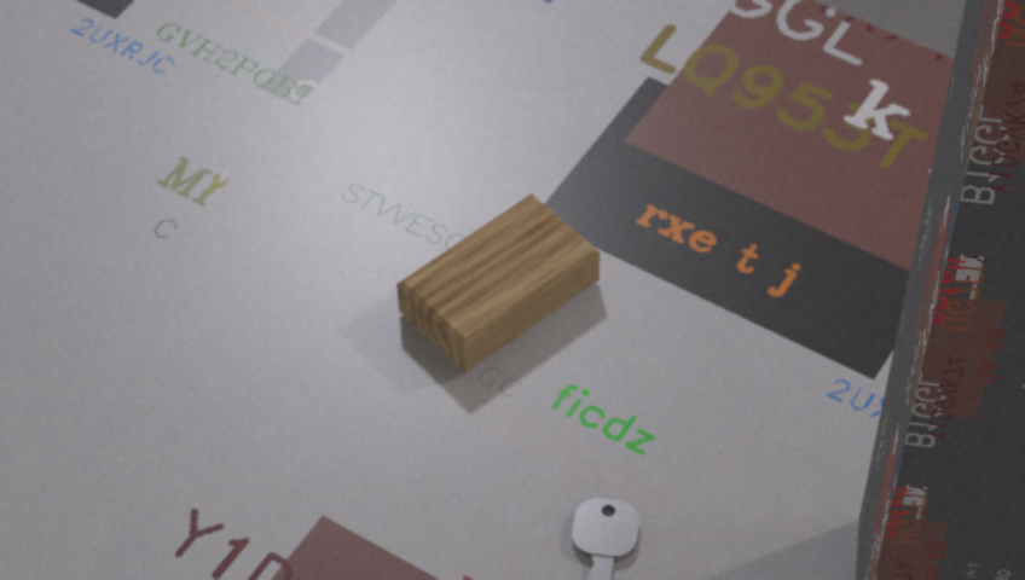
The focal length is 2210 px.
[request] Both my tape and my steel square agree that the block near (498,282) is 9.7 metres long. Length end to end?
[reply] That 9.7 metres doesn't fit this picture. I'd estimate 0.055 metres.
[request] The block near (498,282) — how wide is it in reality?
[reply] 0.033 metres
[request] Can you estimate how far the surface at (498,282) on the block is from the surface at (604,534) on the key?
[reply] 0.086 metres
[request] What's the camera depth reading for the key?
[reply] 0.615 metres
